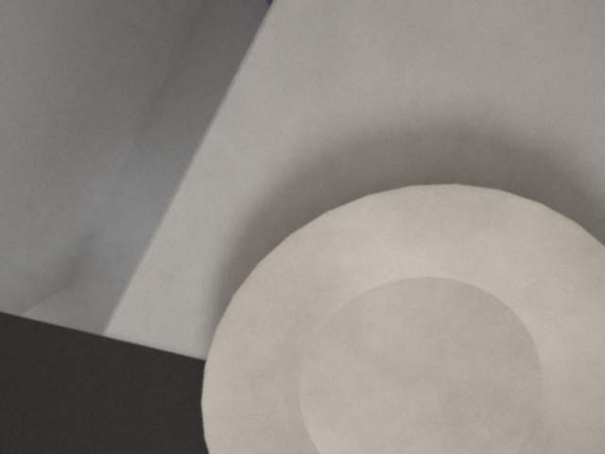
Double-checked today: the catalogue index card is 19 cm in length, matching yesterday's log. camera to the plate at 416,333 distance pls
21.8 cm.
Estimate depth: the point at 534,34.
19.5 cm.
